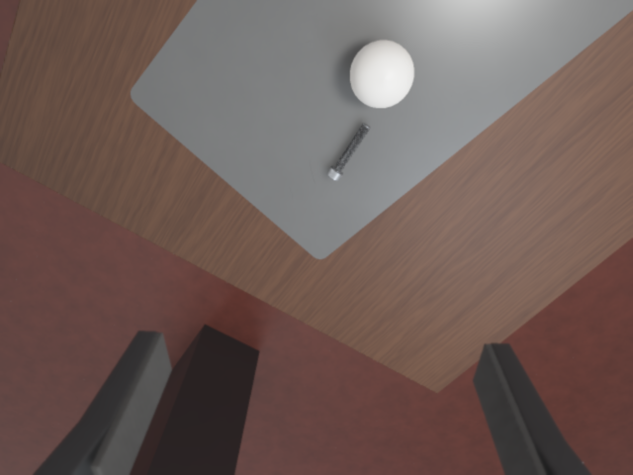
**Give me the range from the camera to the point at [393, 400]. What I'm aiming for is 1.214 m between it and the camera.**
1.663 m.

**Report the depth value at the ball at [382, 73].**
0.351 m.

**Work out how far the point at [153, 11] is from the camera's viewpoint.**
0.383 m.

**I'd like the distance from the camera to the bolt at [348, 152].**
0.432 m.

